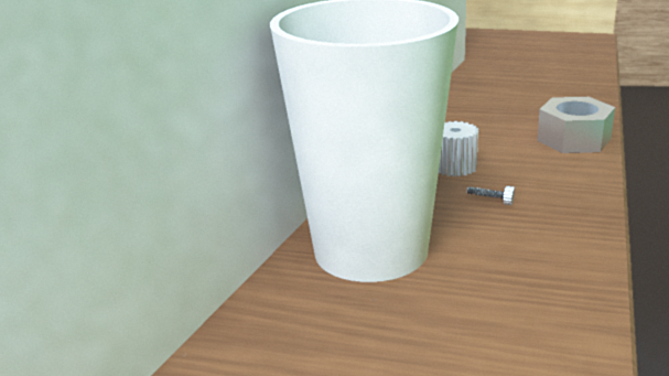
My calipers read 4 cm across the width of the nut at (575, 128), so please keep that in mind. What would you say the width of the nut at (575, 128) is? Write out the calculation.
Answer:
Physical span ≈ 4.0 cm (your figure)
So the width is 4.0 cm.
